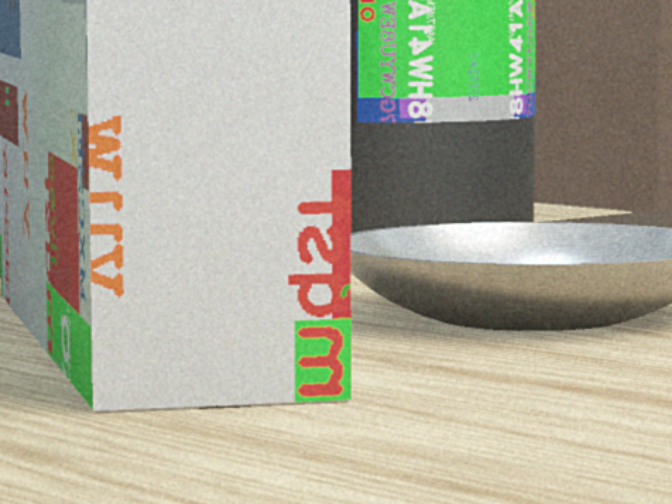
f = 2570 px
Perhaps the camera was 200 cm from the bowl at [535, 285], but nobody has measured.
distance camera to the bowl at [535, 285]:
62 cm
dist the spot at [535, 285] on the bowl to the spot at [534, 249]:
9 cm
